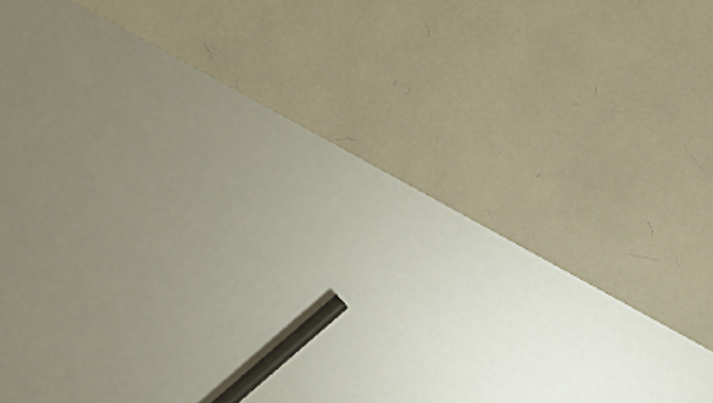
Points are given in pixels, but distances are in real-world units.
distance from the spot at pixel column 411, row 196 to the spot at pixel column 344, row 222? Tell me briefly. About 2.7 centimetres.
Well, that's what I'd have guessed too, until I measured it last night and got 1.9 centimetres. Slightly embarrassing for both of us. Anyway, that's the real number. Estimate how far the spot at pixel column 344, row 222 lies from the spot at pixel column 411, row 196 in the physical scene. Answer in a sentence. You said it's 1.9 centimetres.
